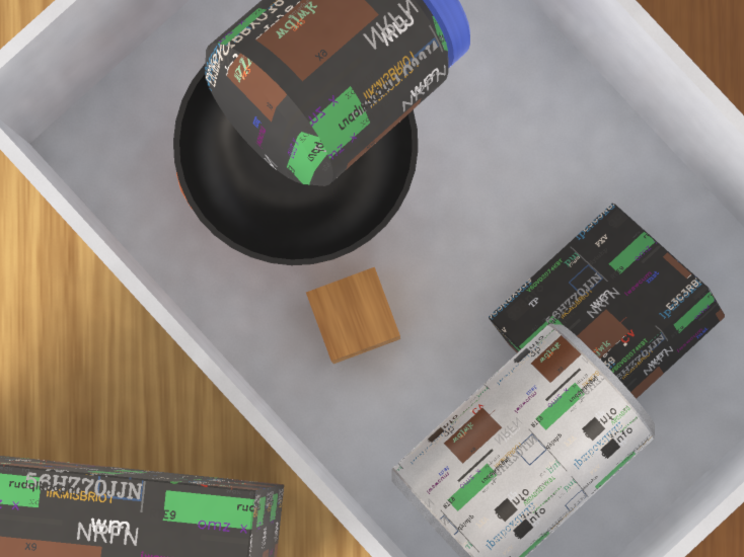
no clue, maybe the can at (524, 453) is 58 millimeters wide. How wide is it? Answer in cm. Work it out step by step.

Distance ≈ 110.9 cm
Edge pixels: (472, 395), (576, 508)
Apparent span = √((576 − 472)² + (508 − 395)²) = 154 px
Focal length ≈ 2360 px
True span = distance × apparent span / focal length = 110.9 × 154 / 2360 = 7.2 cm
